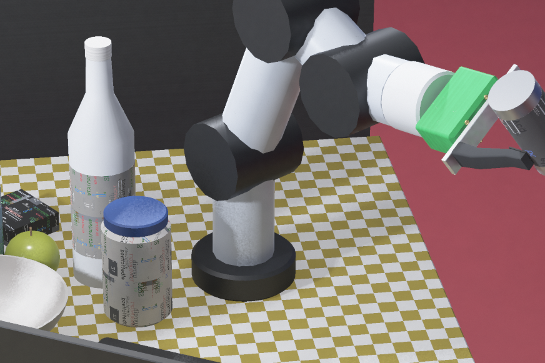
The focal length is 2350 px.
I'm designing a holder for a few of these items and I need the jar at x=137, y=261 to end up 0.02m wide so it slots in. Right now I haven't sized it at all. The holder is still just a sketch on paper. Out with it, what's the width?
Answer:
around 0.08m
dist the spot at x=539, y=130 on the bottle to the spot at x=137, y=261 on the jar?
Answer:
around 0.56m
